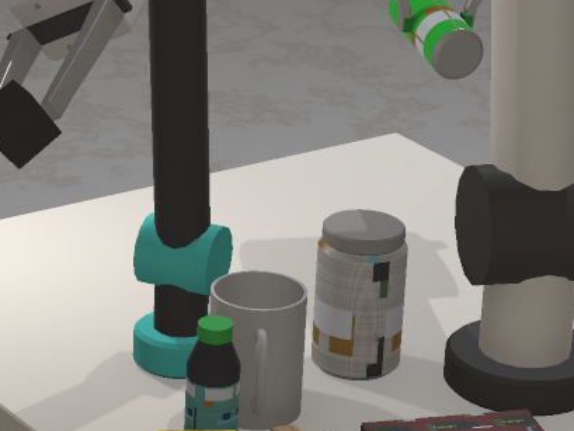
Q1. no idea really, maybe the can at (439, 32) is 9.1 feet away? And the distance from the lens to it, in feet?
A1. 8.6

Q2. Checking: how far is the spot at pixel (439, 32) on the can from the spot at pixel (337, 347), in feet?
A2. 1.2

